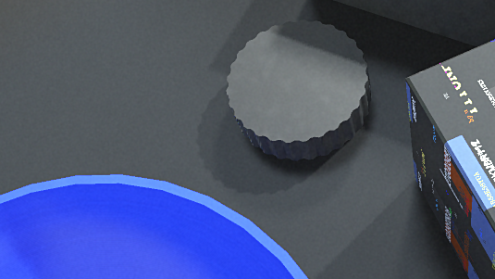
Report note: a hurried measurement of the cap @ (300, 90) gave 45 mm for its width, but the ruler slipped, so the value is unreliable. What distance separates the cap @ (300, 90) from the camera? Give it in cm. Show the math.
Actual size ~ 5.2 cm
Endpoints: (232, 111), (367, 69)
Apparent size = sqrt((367 - 232)**2 + (111 - 69)**2) = 141 px
Focal length ~ 770 px
Depth = focal length * actual size / apparent size = 770 * 5.2 / 141 = 28.4 cm
